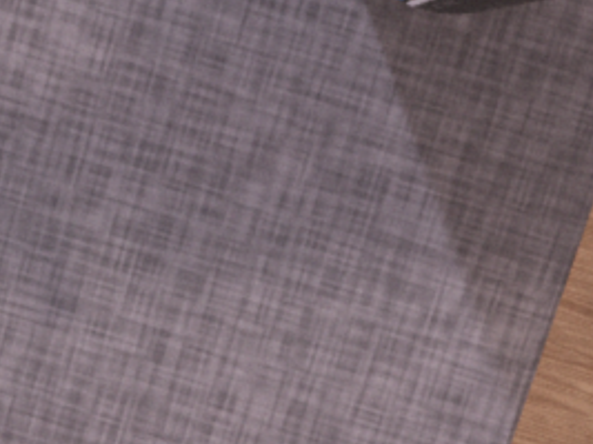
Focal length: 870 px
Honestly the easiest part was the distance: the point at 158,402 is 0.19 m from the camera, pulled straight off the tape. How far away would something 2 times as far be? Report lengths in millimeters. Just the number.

380

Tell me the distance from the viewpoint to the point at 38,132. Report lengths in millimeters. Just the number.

178

